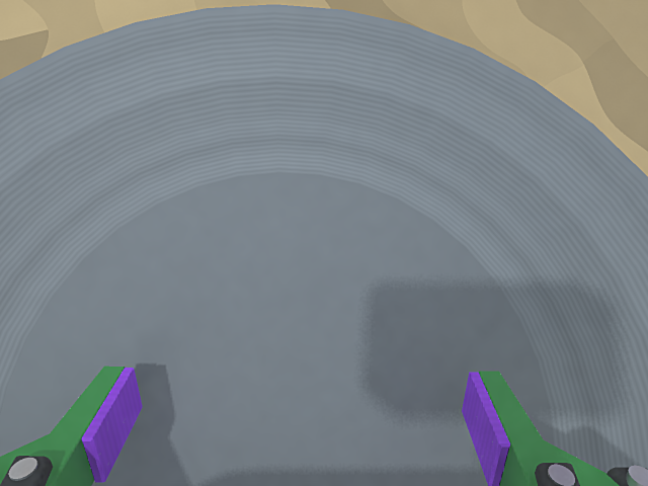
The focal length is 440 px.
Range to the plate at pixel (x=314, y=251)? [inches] Measured from the camera, the plate at pixel (x=314, y=251) is 5.4 inches away.
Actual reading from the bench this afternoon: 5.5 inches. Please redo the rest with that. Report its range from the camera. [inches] The camera sees the plate at pixel (x=314, y=251) at a depth of 5.5 inches.
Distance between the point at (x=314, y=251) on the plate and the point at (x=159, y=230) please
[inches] The vector from the point at (x=314, y=251) on the plate to the point at (x=159, y=230) has a length of 1.9 inches.
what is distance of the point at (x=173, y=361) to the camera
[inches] The camera is separated from the point at (x=173, y=361) by 5 inches.
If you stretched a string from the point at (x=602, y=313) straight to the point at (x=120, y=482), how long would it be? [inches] The straight-line distance between the point at (x=602, y=313) and the point at (x=120, y=482) is 5.7 inches.
